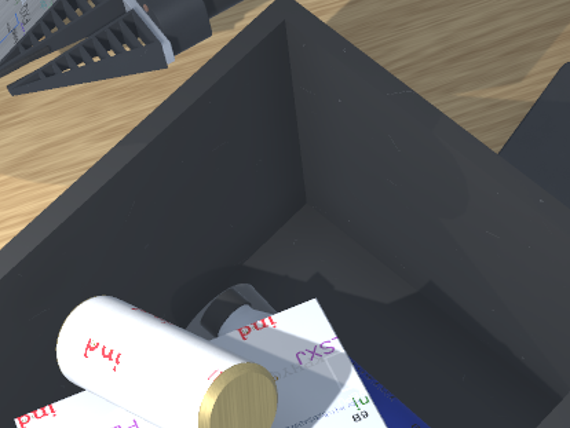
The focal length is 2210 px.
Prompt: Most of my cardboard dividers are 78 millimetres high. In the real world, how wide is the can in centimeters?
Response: Around 5.2 cm across.

